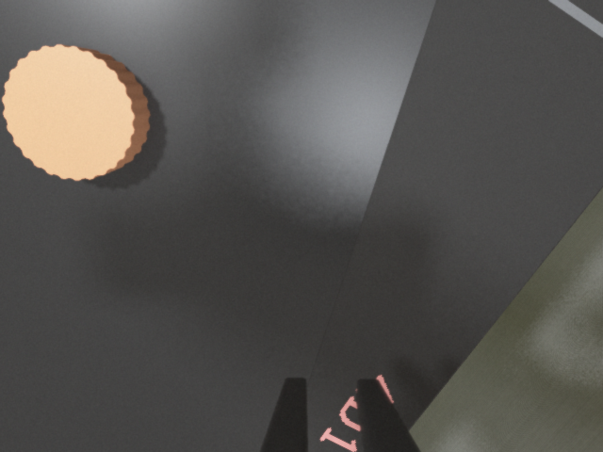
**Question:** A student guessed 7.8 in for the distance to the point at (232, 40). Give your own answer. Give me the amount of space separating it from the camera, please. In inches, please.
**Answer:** 7.4

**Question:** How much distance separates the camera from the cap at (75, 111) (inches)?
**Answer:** 7.1

